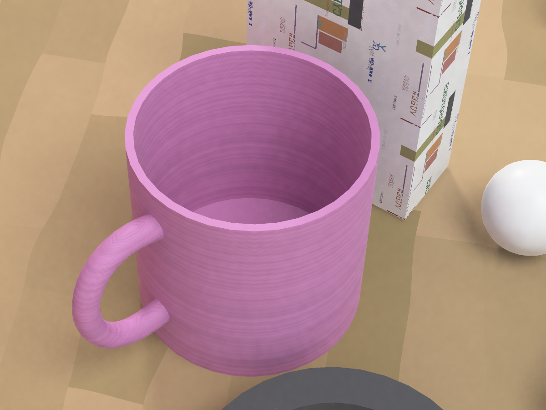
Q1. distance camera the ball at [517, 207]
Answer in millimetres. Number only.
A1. 494

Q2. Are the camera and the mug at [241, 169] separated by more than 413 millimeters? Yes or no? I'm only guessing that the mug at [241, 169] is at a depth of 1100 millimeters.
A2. Yes.

